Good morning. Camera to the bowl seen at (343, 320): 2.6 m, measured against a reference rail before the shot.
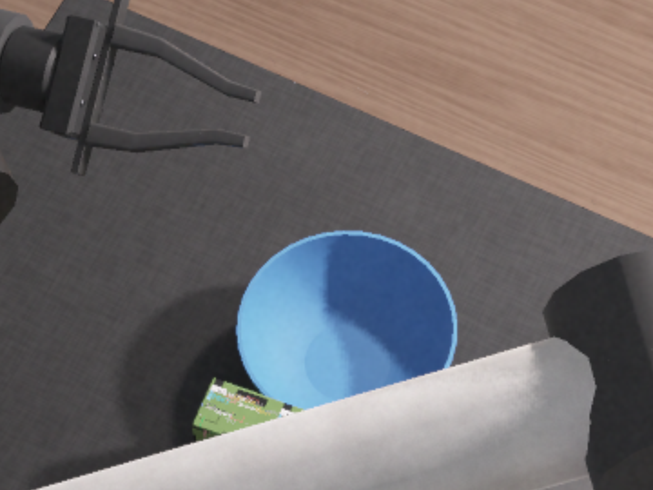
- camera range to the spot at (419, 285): 2.57 m
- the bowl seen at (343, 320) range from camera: 2.6 m
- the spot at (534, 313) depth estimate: 2.61 m
